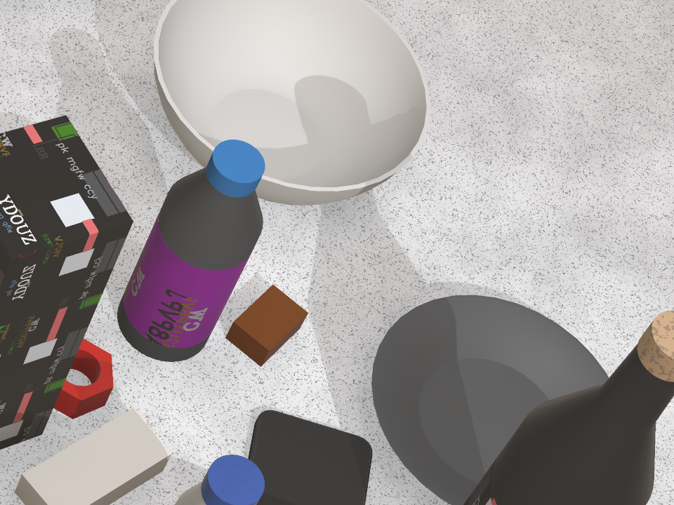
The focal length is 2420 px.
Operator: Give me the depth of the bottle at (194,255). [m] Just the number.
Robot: 1.347
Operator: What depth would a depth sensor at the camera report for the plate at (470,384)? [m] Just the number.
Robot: 1.484
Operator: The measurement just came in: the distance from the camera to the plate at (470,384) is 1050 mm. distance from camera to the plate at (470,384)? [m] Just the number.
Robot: 1.05
